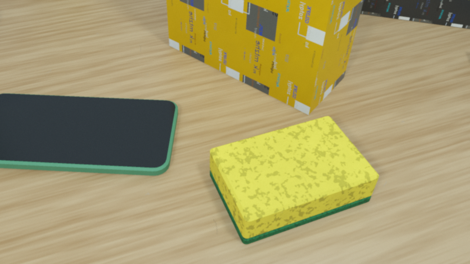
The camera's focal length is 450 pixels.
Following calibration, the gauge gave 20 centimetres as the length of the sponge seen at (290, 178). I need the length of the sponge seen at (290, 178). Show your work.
Physical size ~ 20.0 cm, as given
There's nothing to calculate: the length is 20.0 cm.
